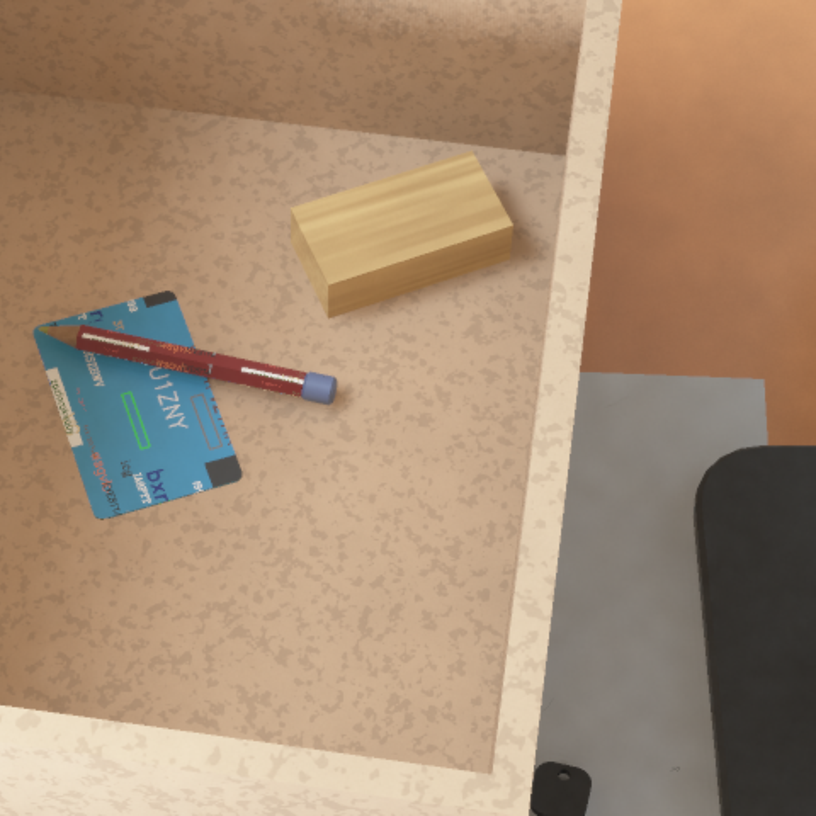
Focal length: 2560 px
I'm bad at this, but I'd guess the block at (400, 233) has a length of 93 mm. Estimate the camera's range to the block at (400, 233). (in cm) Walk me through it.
True size ≈ 7.5 cm
Opposite edges: (302, 265), (498, 201)
Size in pixels = √((498 - 302)² + (265 - 201)²) = 206 px
Depth = focal length × true size / size in pixels = 2560 × 7.5 / 206 = 93.2 cm
